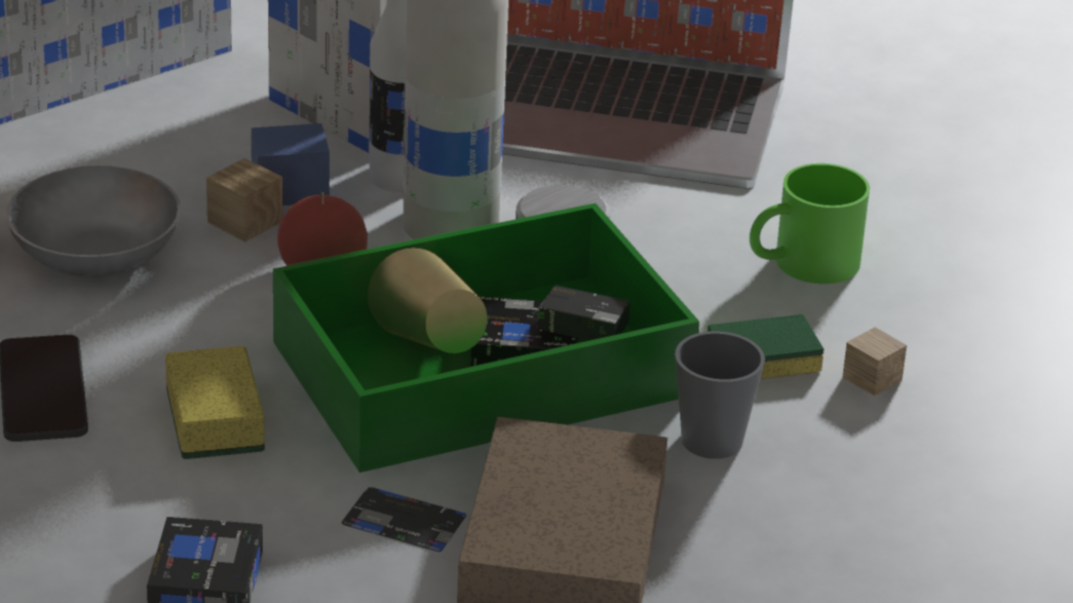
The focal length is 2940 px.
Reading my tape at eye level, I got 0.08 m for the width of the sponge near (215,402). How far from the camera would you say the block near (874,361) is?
2.72 m
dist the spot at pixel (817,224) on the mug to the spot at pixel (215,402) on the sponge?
0.63 m
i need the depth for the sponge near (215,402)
2.64 m
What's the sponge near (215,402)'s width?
0.08 m
